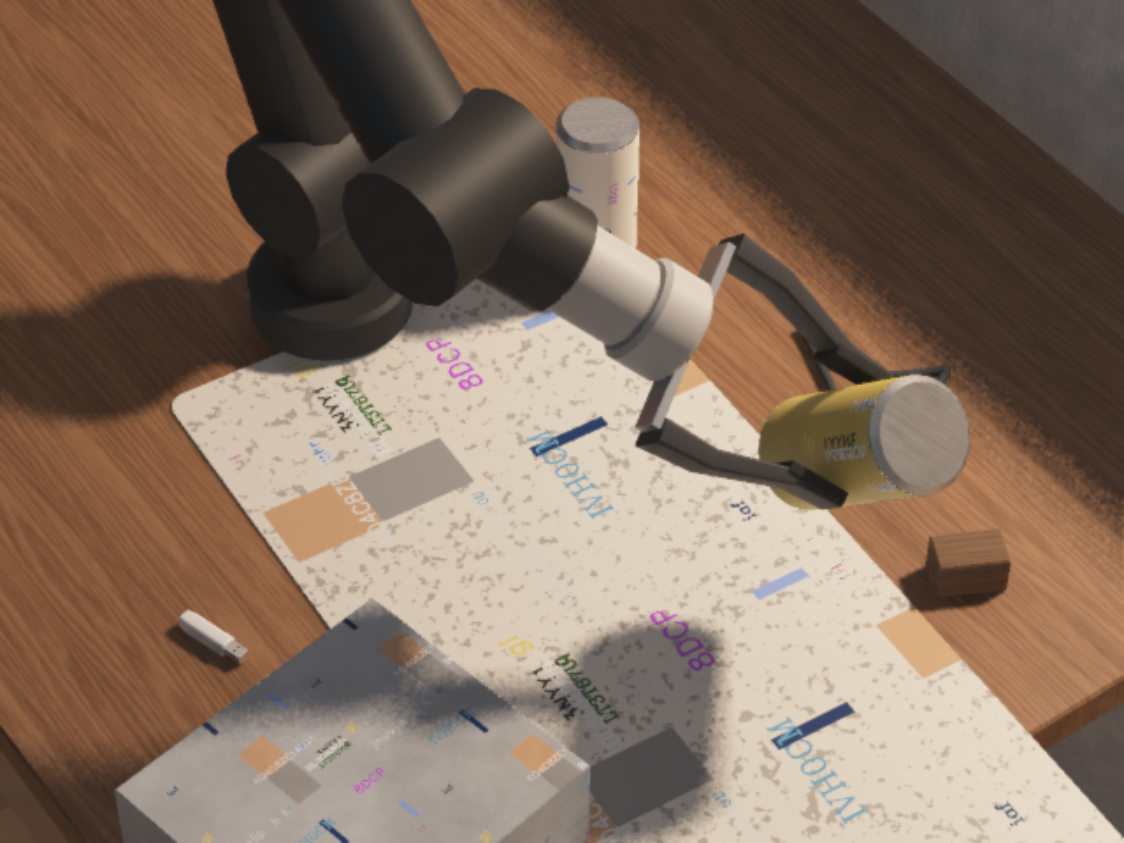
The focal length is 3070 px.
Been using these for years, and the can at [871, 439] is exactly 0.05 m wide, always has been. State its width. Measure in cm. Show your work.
True span = 5.0 cm (your figure)
No estimate is needed, so the answer is 5.0 cm.
